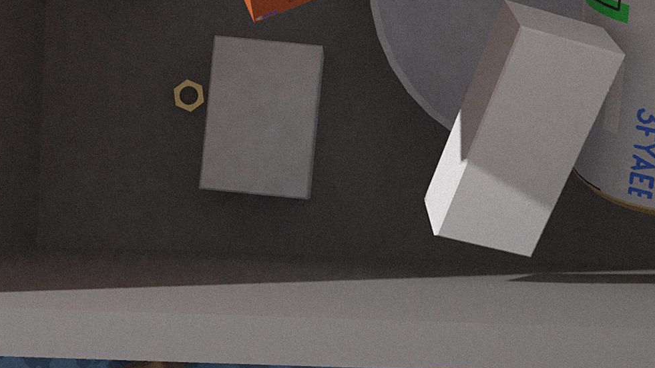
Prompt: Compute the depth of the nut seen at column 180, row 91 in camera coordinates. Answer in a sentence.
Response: The distance between the lens and the nut seen at column 180, row 91 is 46.5cm.

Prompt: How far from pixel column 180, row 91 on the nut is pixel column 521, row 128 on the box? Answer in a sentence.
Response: The straight-line distance between pixel column 521, row 128 on the box and pixel column 180, row 91 on the nut is 18.7cm.

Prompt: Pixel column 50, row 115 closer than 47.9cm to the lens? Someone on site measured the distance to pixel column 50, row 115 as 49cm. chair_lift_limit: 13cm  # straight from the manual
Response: nope

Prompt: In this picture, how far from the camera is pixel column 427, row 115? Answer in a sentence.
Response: The range from the camera to pixel column 427, row 115 is 48.7cm.

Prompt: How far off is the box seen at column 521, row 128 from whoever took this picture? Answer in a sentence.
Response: The range from the camera to the box seen at column 521, row 128 is 34.5cm.

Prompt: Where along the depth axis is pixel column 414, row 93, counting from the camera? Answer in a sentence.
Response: Relative to the camera, pixel column 414, row 93 sits at a depth of 43.4cm.

